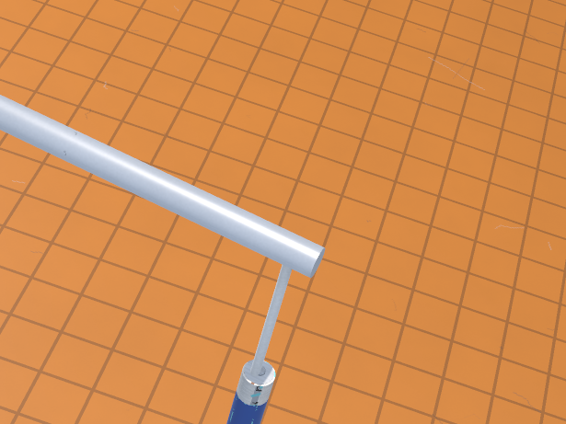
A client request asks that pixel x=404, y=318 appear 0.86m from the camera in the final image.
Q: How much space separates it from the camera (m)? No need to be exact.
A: 0.71m
